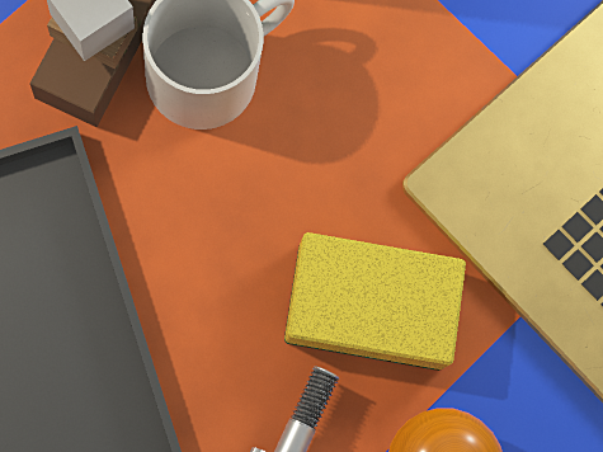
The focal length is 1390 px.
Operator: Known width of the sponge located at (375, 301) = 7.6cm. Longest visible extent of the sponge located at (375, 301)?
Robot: Around 11.4cm
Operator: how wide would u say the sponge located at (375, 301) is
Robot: 7.6cm
